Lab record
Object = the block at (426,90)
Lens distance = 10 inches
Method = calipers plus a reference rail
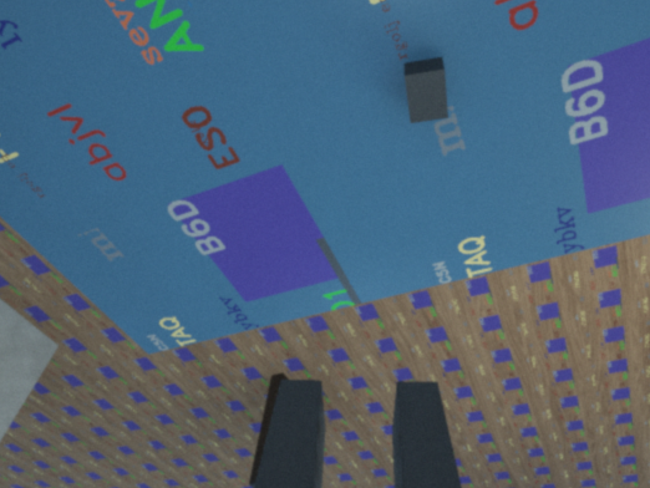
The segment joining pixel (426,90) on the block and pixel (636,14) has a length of 4 inches.
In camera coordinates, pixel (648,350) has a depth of 42 inches.
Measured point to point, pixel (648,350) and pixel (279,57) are 45 inches apart.
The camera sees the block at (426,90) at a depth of 10 inches.
